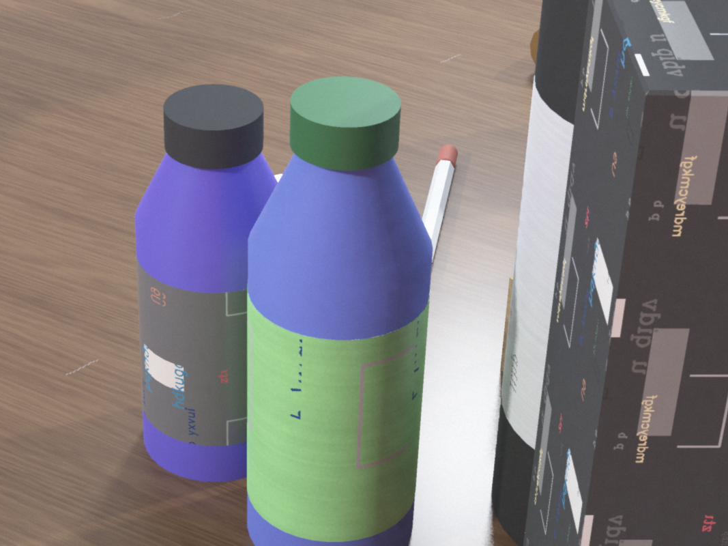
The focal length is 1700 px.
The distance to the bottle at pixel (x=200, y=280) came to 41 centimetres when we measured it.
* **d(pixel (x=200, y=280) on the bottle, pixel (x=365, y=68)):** 26 centimetres.
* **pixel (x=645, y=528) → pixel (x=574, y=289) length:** 5 centimetres.
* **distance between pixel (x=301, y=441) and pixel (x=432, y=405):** 9 centimetres.
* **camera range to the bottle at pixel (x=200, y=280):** 41 centimetres.
